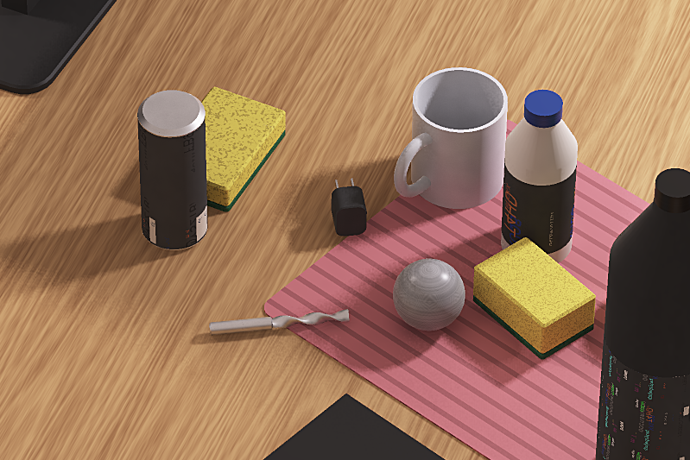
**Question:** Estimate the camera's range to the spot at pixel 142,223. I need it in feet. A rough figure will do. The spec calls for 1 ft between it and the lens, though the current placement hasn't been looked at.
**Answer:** about 11 ft

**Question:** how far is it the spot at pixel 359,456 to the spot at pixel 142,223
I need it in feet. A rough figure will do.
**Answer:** about 1 ft

